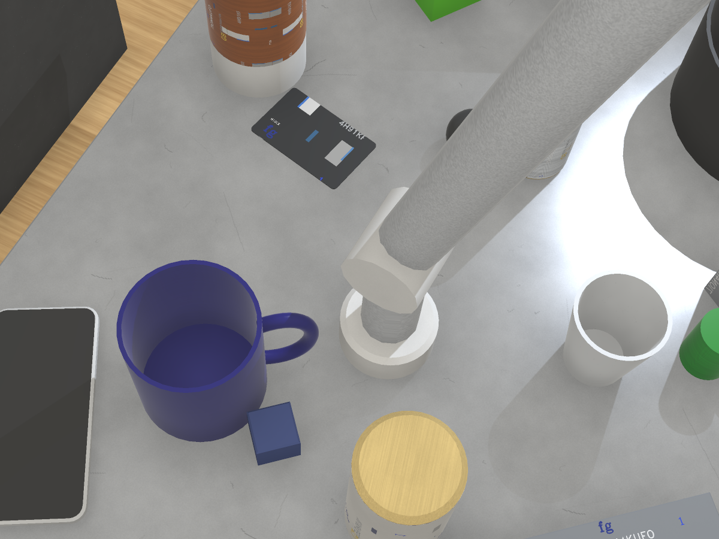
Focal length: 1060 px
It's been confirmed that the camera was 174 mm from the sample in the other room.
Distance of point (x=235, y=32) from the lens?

about 776 mm

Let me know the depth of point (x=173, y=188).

about 805 mm

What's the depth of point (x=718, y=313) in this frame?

about 729 mm

